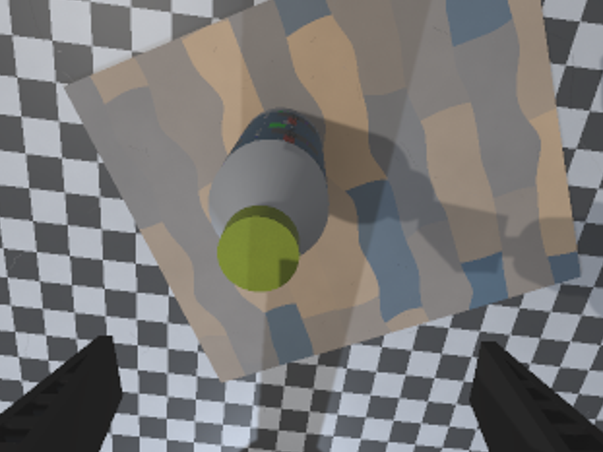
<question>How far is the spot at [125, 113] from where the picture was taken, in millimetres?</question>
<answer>~345 millimetres</answer>
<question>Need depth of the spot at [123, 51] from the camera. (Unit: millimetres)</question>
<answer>~333 millimetres</answer>
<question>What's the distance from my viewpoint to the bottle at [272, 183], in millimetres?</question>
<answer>~208 millimetres</answer>
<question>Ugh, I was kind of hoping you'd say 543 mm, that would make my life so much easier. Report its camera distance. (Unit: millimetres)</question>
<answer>~208 millimetres</answer>
